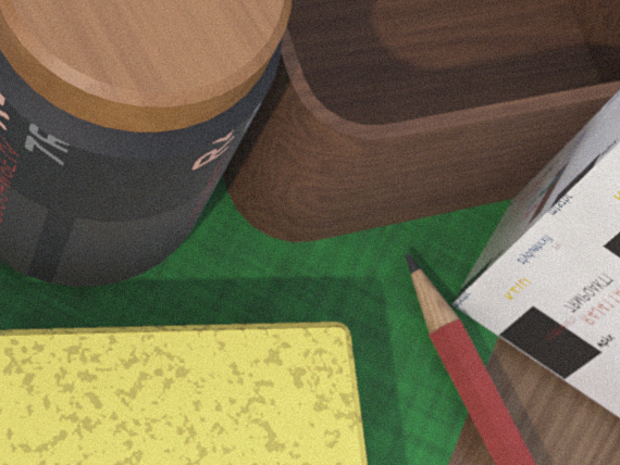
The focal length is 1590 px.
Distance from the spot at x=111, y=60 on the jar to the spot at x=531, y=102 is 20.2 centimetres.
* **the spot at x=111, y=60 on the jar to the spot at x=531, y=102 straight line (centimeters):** 20.2
